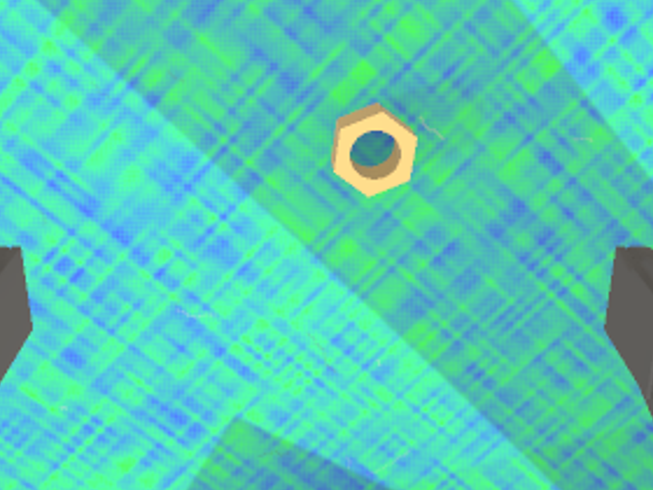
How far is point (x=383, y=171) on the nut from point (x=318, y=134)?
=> Just about 1.9 cm.
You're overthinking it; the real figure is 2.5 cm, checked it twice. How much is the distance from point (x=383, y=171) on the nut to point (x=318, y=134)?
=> I get 2.5 cm.
